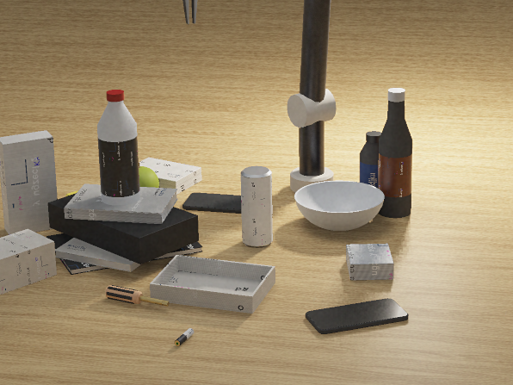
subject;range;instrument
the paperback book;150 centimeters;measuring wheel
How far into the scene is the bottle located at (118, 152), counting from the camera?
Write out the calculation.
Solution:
Actual size ≈ 19.8 cm
Edges: (115, 89), (120, 205)
Size in the image = sqrt((120 - 115)^2 + (205 - 89)^2) = 116 px
Focal length ≈ 1430 px
Depth = focal length * actual size / size in the image = 1430 * 19.8 / 116 = 244.1 cm
